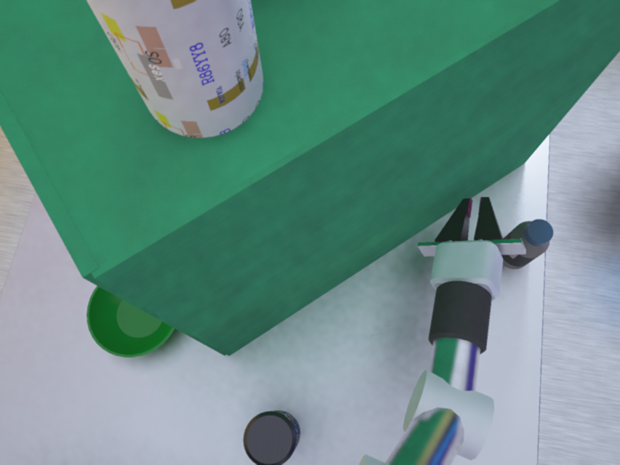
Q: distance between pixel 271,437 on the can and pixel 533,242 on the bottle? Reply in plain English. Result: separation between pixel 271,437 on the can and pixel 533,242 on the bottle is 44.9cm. 44.9cm
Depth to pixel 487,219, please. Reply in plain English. That's 76.6cm.
